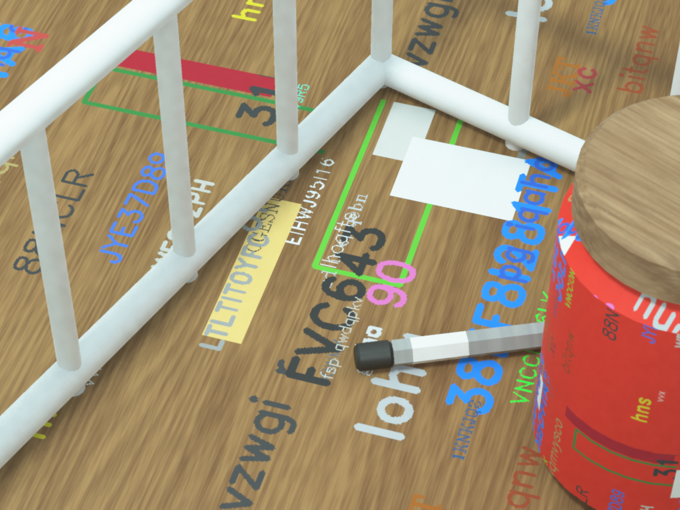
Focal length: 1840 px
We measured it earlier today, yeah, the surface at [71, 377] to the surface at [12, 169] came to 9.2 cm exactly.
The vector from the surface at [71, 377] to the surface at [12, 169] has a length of 9.2 cm.
